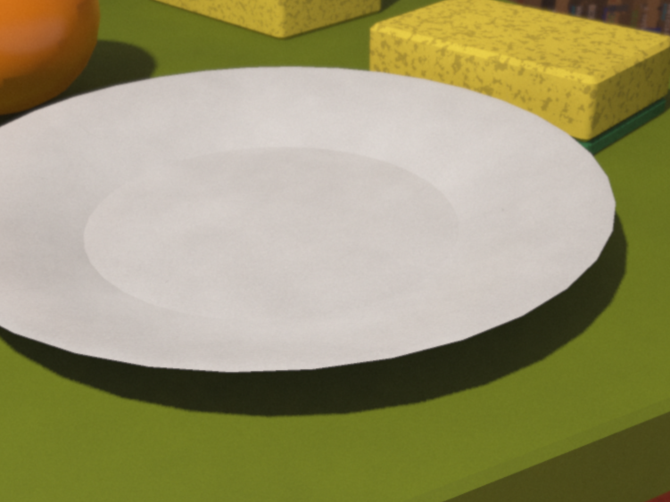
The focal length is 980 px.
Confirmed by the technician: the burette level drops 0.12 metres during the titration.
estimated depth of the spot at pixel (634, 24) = 2.834 metres.
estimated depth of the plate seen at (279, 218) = 0.289 metres.
